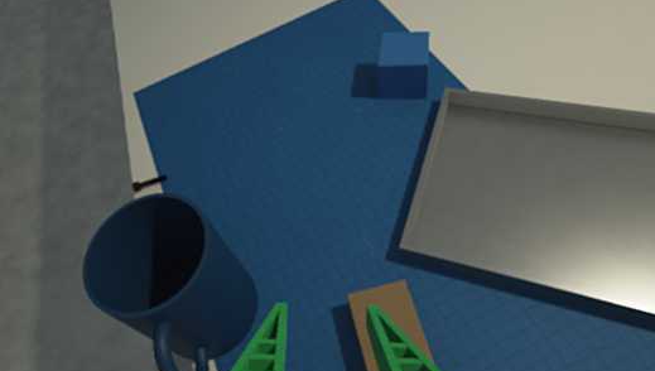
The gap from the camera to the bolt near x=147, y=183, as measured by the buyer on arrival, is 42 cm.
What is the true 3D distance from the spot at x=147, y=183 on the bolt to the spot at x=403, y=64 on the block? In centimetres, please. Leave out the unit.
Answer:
25.6
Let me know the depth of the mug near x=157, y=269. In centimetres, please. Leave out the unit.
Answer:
34
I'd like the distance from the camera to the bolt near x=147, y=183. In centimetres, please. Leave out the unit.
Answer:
42
